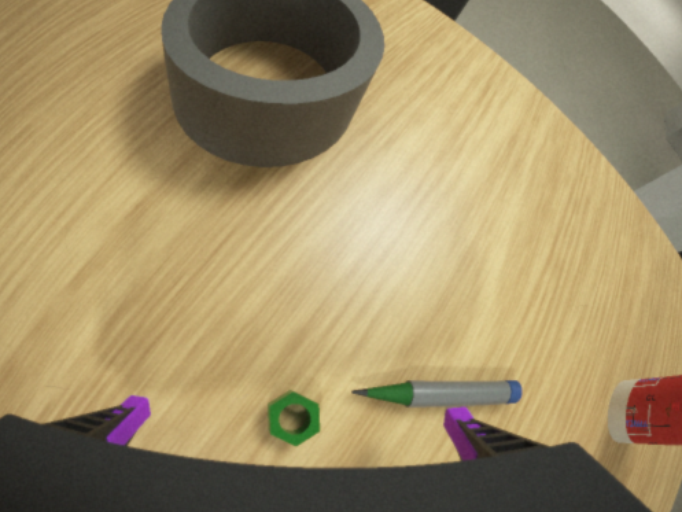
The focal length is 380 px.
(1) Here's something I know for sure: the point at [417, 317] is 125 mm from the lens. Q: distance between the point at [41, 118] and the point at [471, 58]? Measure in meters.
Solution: I get 0.204 m.
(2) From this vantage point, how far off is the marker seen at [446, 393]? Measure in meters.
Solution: 0.111 m from the camera.
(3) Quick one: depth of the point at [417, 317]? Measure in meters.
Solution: Depth: 0.125 m.
